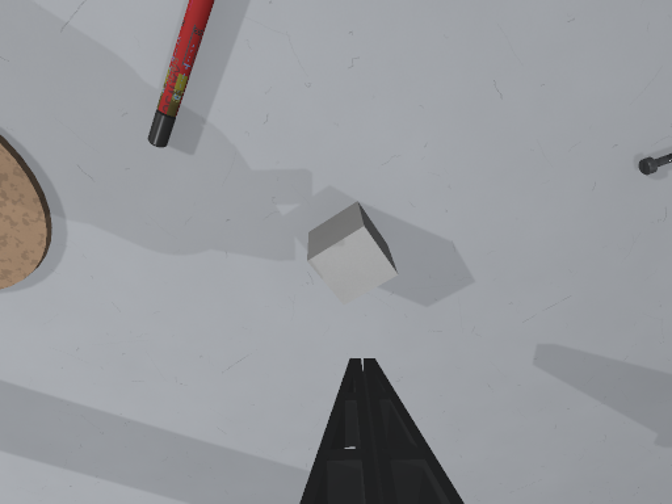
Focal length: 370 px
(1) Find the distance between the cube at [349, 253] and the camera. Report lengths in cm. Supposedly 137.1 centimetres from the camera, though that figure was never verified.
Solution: about 15.6 centimetres
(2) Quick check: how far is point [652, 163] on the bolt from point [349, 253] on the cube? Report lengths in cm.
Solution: about 14.3 centimetres
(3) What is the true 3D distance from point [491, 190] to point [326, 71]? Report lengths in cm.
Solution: about 9.4 centimetres
